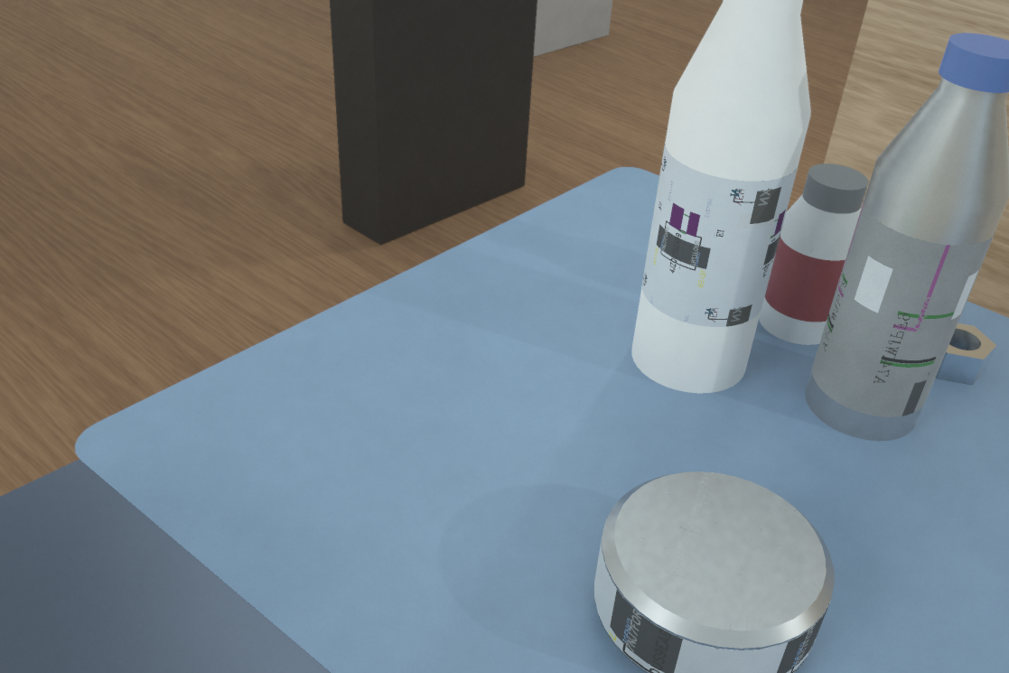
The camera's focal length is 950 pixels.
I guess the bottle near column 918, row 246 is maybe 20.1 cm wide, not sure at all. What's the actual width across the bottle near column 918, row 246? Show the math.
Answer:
Depth ~ 40.6 cm
Edges: (860, 210), (983, 259)
Span in pixels = sqrt((983 - 860)**2 + (259 - 210)**2) = 132 px
Physical span = depth * span in pixels / focal length = 40.6 * 132 / 950 = 5.6 cm
